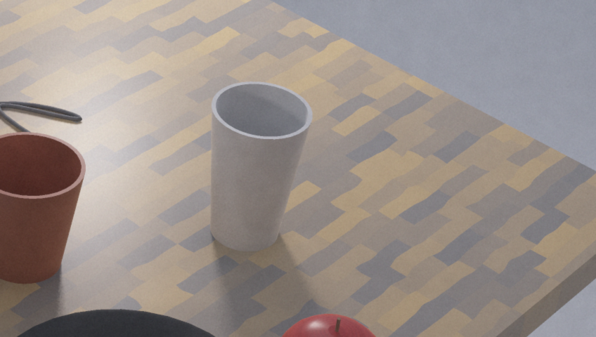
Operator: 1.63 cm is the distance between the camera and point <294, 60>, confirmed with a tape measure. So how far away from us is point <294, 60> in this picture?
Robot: That 1.63 cm doesn't fit this picture. I'd estimate 1.63 meters.
